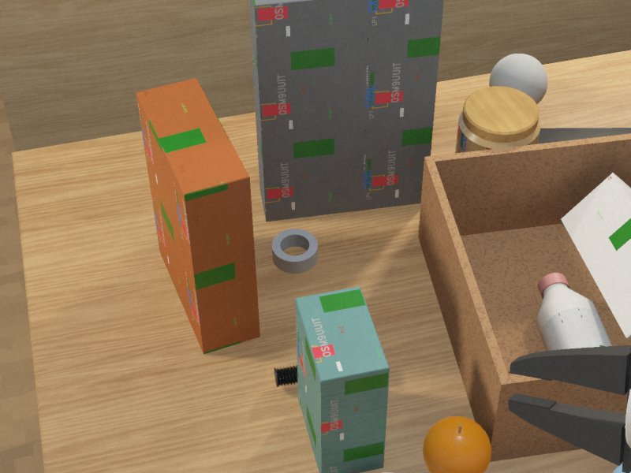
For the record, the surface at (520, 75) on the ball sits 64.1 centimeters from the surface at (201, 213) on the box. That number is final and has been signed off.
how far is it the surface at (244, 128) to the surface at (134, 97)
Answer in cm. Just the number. 29.4
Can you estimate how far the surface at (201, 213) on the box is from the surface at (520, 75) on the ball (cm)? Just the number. 64.1
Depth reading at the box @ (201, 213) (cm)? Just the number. 127.2
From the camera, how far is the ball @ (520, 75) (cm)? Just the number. 170.1
